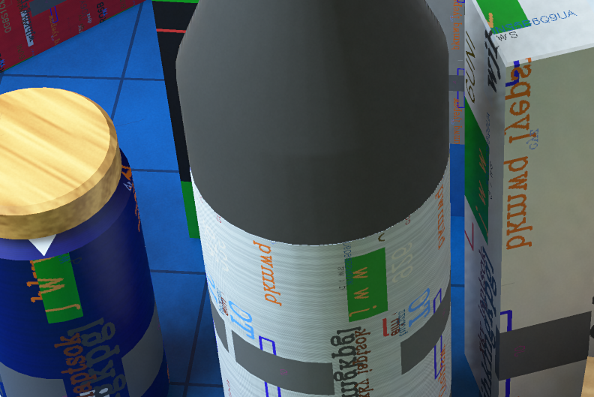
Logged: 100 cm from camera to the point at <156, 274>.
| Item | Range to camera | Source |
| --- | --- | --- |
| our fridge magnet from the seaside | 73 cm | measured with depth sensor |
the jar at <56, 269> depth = 81 cm
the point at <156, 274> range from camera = 100 cm
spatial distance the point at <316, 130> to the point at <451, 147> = 30 cm
